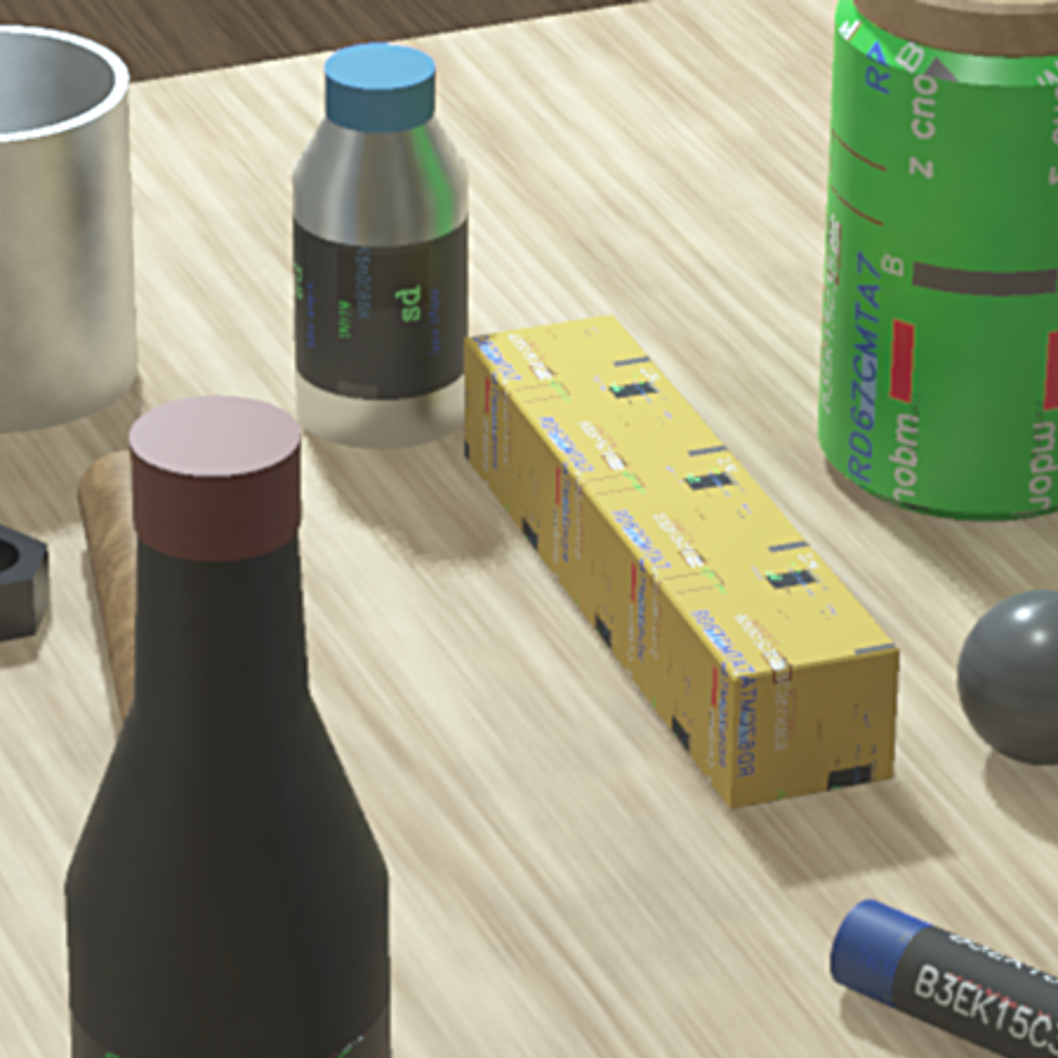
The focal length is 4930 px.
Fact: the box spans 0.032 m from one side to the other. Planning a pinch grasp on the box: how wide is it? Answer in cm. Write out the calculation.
Physical span ≈ 3.2 cm (given)
So the width is 3.2 cm.
